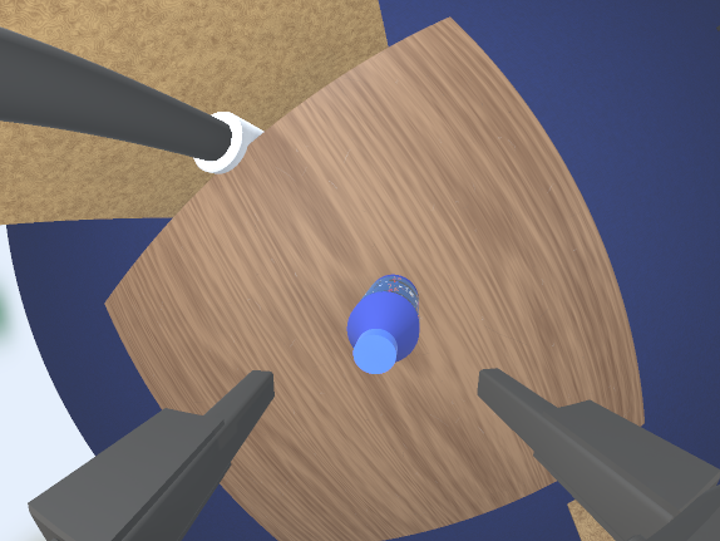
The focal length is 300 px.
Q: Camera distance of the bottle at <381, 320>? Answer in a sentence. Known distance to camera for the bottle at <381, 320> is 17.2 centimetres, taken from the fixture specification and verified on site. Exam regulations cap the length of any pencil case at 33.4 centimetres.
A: No need to estimate: it's 17.2 centimetres.
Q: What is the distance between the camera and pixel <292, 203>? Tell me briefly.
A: Depth: 28.4 centimetres.
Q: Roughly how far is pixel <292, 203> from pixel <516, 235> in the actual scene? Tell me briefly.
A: Straight line: 21.4 centimetres.
